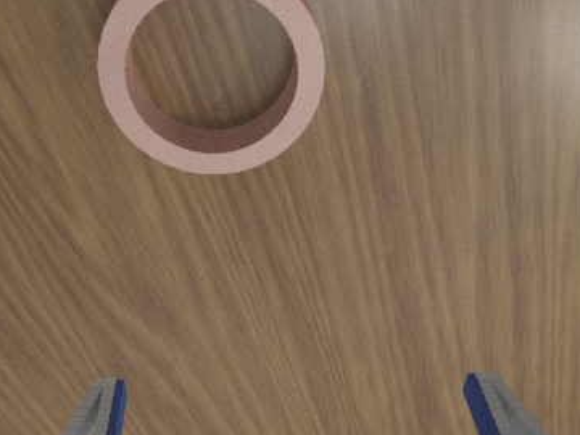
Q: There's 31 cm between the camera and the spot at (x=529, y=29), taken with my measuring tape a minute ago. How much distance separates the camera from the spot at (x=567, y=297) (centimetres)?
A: 41.5 cm
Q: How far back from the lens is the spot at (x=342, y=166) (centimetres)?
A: 34.5 cm
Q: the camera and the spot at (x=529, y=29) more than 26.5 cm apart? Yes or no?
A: yes
